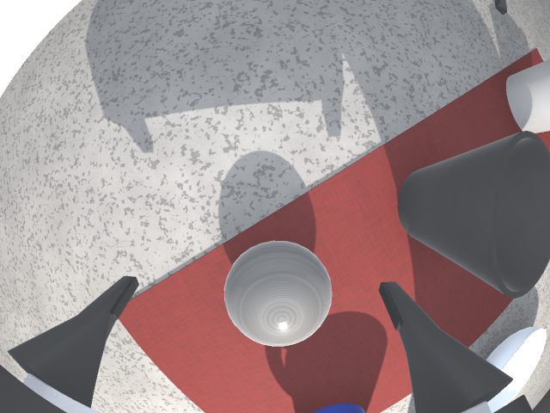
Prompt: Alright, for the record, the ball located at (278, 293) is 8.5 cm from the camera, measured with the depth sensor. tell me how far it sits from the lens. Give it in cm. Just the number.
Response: 8.5

